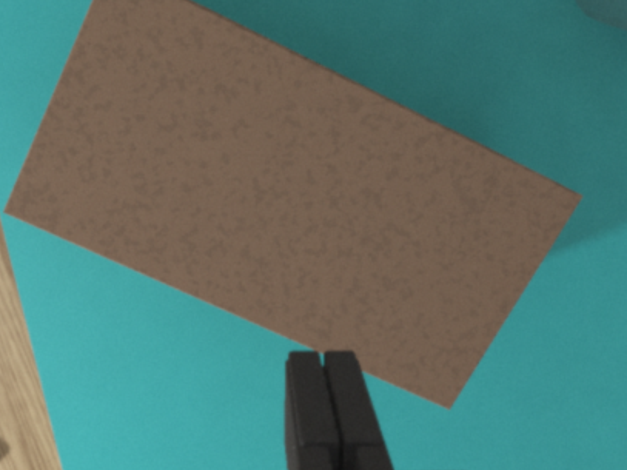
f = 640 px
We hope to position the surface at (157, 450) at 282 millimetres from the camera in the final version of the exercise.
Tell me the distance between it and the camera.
373 millimetres
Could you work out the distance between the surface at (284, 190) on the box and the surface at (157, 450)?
206 millimetres
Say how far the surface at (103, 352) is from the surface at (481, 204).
216 millimetres
